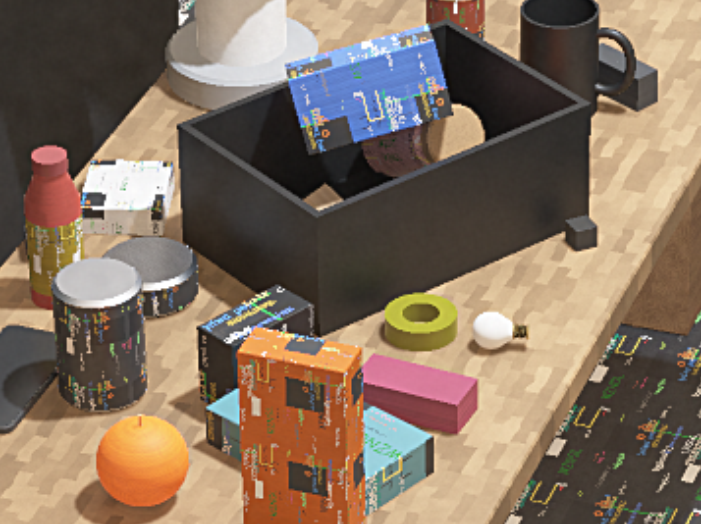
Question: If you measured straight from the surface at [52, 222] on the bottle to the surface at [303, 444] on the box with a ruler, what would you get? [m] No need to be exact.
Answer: 0.4 m

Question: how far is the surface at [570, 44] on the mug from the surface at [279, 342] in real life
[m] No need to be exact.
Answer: 0.7 m

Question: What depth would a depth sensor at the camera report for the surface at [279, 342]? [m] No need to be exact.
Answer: 3.1 m

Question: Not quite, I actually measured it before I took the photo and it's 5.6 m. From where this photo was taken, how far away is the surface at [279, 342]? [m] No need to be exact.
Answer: 5.6 m

